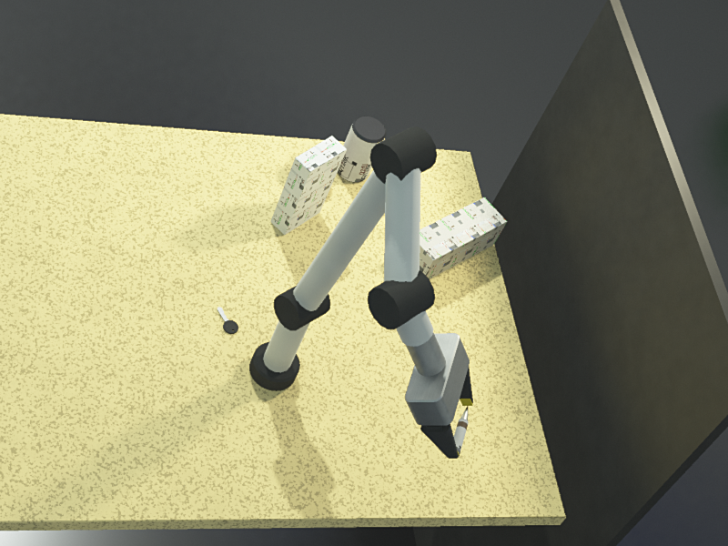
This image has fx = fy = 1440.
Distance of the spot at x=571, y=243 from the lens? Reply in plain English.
Looks like 2.7 m.

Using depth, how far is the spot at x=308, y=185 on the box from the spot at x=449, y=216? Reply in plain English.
I get 0.3 m.

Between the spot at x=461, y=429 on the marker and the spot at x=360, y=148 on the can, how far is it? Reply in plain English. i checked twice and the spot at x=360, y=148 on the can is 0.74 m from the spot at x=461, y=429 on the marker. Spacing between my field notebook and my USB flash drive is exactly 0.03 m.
It's 0.74 m, as stated.

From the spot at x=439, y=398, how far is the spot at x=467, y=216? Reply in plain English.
Straight line: 0.76 m.

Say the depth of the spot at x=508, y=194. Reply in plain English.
The camera is 2.96 m from the spot at x=508, y=194.

